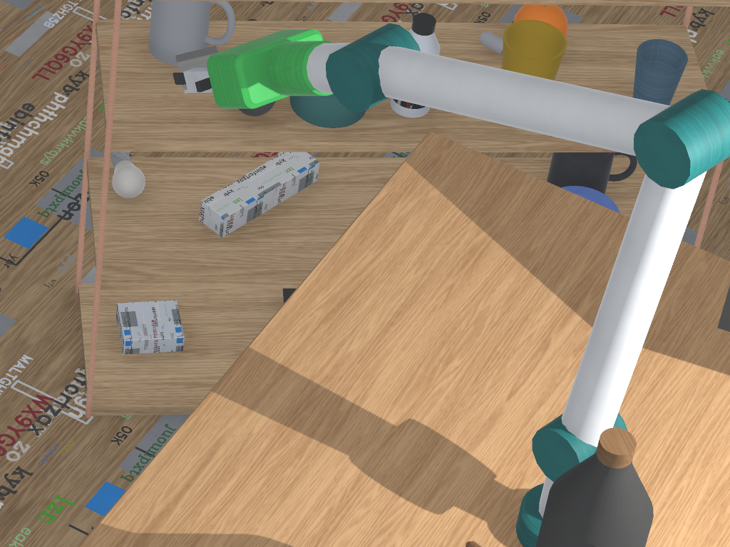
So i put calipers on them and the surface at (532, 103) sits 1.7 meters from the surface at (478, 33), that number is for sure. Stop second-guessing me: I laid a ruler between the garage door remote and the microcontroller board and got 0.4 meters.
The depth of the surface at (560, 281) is 3.3 meters.
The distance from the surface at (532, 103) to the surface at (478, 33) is 1.7 meters.
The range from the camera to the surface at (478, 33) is 4.4 meters.
